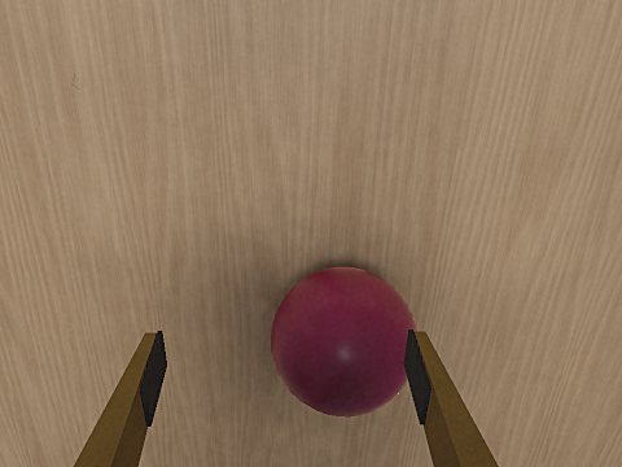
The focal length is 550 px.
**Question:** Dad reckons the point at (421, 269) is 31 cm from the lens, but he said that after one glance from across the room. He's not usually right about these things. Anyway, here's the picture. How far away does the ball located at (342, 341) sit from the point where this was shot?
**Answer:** 22 cm

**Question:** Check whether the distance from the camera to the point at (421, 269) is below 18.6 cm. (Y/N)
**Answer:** N

